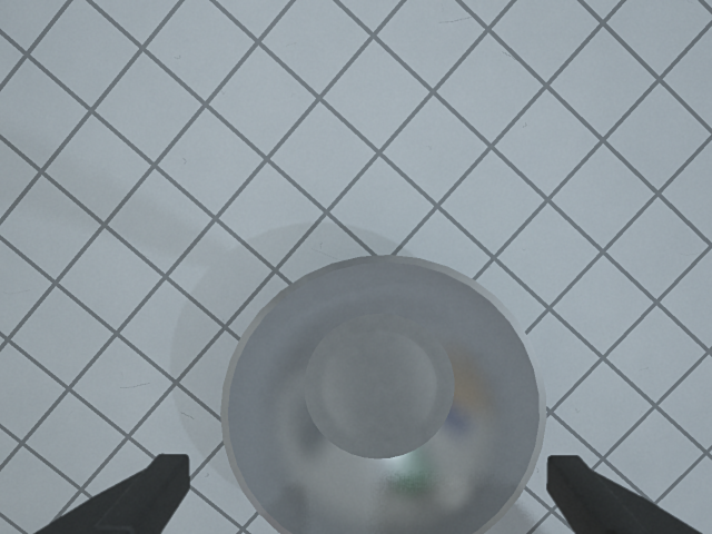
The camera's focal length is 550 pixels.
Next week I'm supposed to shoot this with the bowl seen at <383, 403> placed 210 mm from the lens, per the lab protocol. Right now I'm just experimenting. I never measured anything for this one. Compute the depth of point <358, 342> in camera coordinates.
259 mm
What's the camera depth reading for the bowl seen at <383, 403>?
263 mm
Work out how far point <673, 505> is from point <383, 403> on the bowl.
157 mm
